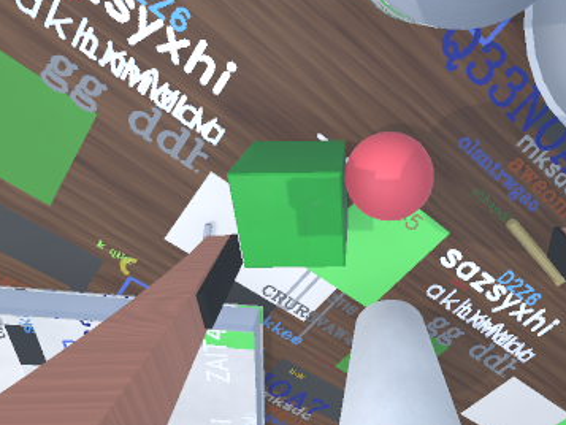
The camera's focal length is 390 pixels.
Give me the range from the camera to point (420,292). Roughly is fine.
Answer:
23 centimetres
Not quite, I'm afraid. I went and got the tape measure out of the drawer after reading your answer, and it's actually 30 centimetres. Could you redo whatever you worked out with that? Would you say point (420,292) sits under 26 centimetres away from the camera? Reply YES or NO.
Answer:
NO
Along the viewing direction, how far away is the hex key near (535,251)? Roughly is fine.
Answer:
26 centimetres
